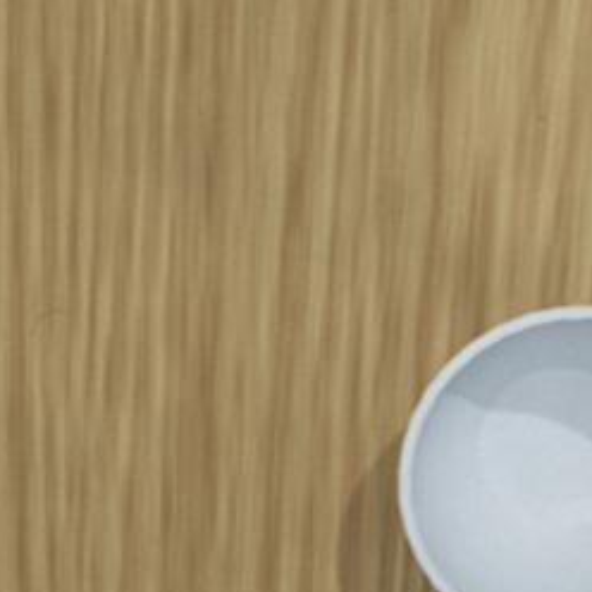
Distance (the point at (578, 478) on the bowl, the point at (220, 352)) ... 0.122 metres
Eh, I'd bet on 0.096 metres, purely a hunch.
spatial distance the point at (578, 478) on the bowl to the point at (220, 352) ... 0.122 metres
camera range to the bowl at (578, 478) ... 0.266 metres
